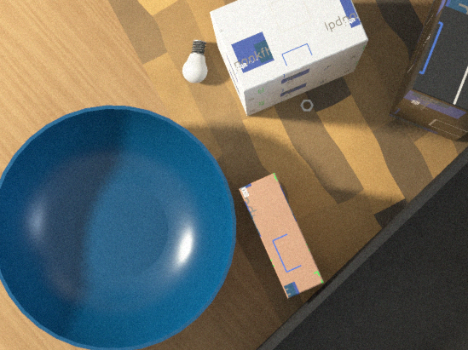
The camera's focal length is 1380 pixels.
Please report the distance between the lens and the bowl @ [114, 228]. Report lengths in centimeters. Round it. I'd say 114 cm.
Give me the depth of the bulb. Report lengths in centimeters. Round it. Its depth is about 113 cm.
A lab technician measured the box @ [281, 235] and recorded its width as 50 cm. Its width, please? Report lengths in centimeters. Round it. That 50 cm doesn't fit this picture. I'd estimate 3 cm.
